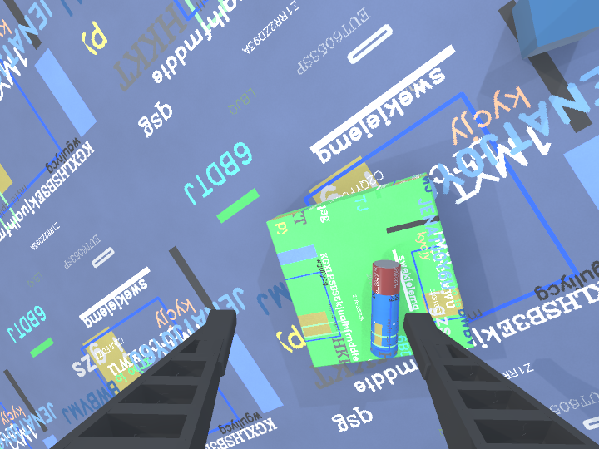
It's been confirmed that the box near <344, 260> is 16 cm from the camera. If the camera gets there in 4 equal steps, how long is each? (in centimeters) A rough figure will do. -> Going by the figure you gave, it's 4 cm.
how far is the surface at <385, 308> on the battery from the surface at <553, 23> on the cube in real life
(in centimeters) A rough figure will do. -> It comes to 12 cm.
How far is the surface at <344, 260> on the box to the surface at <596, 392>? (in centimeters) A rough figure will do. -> 13 cm
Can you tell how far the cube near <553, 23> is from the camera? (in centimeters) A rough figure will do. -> The camera is 12 cm from the cube near <553, 23>.
